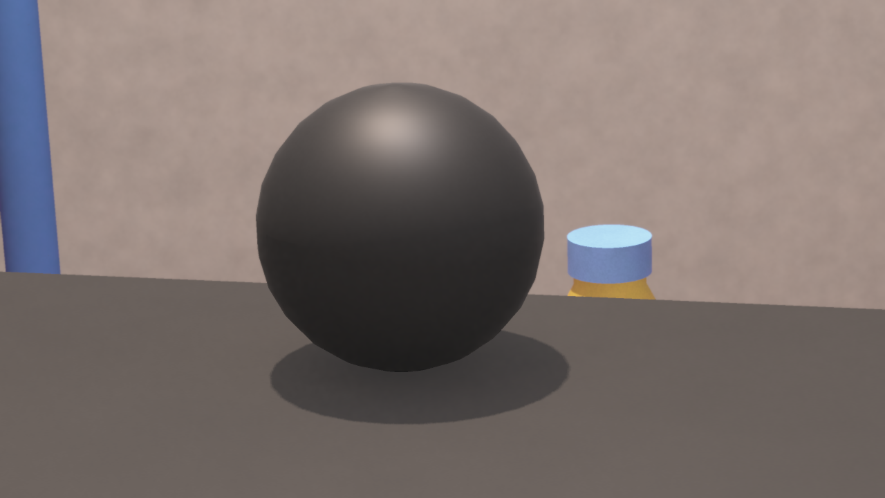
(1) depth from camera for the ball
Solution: 49.1 centimeters
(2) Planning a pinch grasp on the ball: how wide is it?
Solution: 6.5 centimeters
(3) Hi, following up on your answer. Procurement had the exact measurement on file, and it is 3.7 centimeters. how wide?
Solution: 3.7 centimeters
